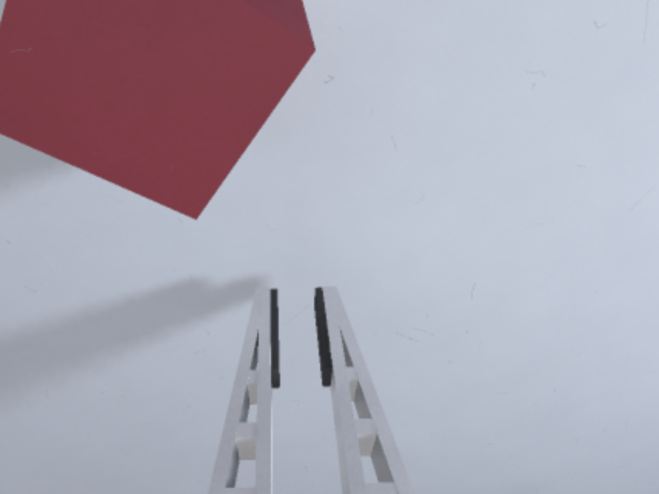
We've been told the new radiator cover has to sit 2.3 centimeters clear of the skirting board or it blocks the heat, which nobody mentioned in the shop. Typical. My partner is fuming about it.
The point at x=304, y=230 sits 13.7 centimeters from the camera.
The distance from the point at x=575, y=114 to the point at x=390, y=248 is 6.4 centimeters.
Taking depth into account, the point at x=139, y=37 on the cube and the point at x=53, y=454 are 25.6 centimeters apart.
